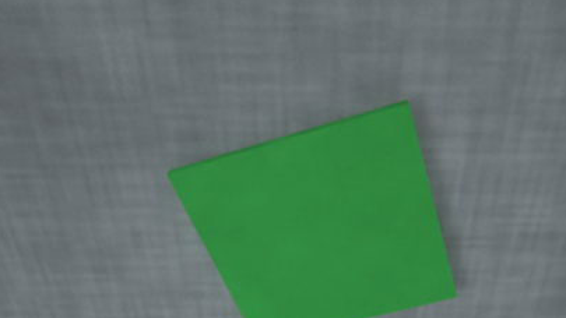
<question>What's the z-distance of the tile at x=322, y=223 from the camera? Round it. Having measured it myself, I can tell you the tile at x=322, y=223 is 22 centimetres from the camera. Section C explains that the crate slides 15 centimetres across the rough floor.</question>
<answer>22 centimetres</answer>
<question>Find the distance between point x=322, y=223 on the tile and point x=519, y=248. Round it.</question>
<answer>9 centimetres</answer>
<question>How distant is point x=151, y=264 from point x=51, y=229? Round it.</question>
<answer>5 centimetres</answer>
